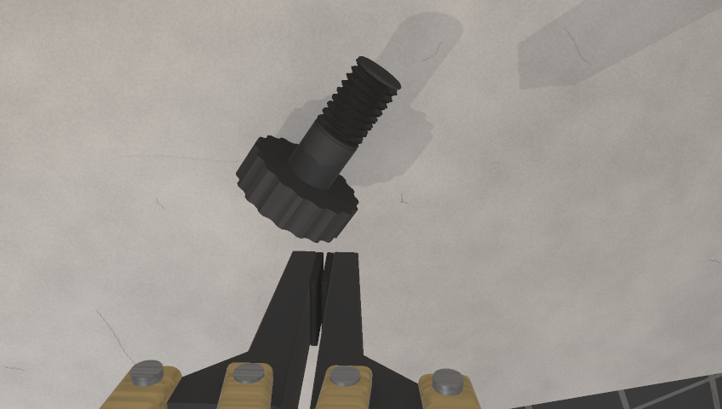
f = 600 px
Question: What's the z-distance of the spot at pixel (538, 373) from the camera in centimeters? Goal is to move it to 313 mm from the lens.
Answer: 28.1 centimetres from the camera.

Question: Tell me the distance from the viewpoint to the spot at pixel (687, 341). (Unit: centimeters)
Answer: About 28.4 centimetres from the camera.

